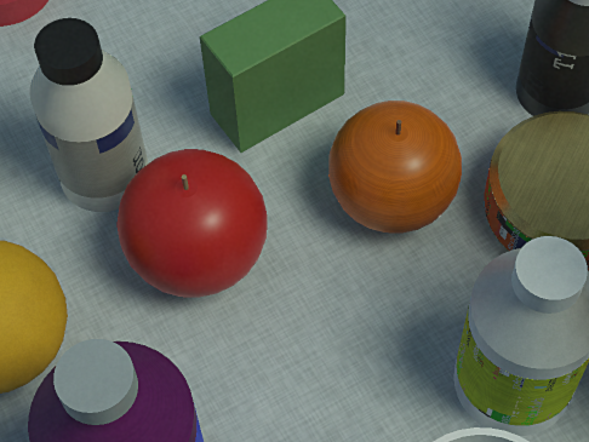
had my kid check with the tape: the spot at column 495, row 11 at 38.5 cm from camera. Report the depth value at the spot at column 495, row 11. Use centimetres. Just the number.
38.5
